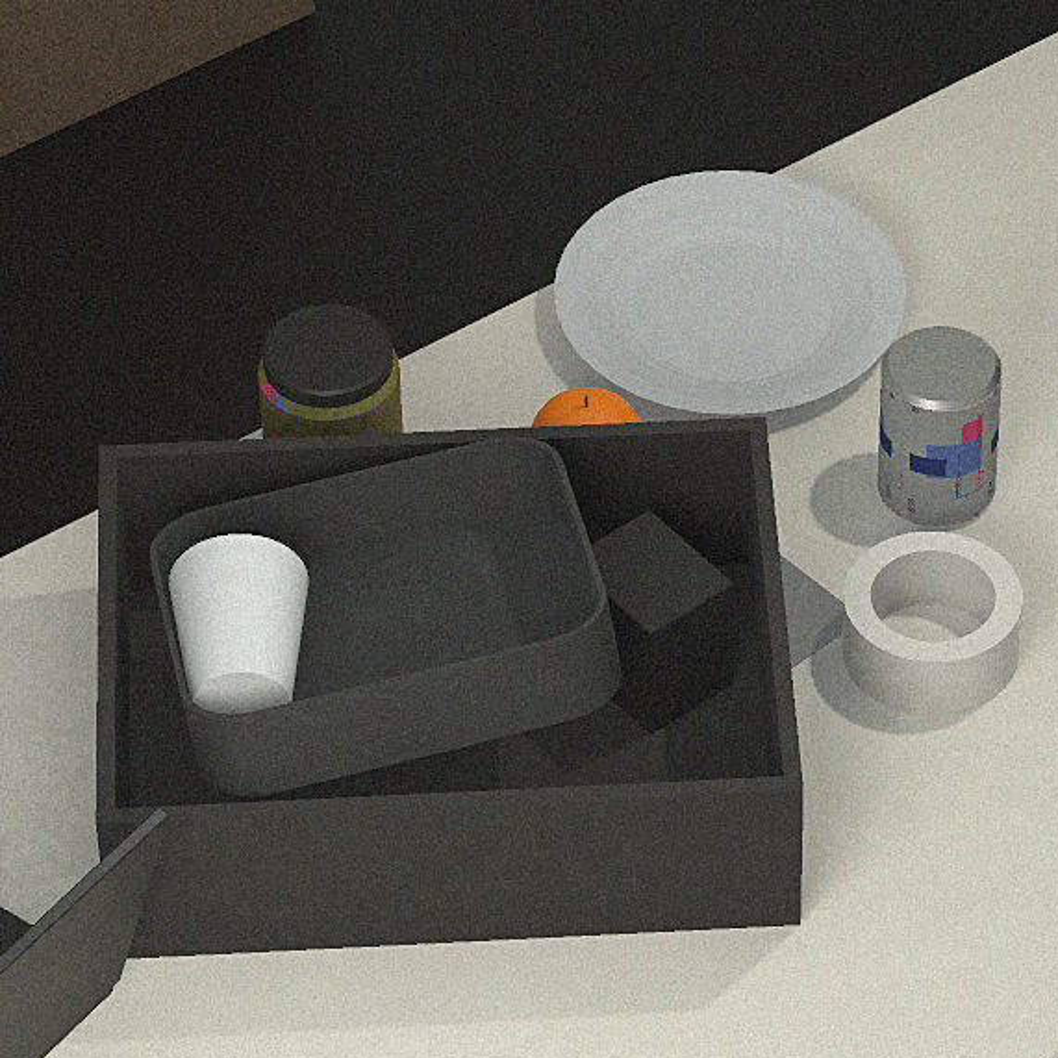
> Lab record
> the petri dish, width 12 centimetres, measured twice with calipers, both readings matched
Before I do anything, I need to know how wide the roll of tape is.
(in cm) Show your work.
Depth ~ 351.4 cm
Endpoints: (843, 623), (1020, 623)
Apparent span = 1020 - 843 = 177 px
Focal length ~ 5850 px
True span = depth * apparent span / focal length = 351.4 * 177 / 5850 = 10.6 cm
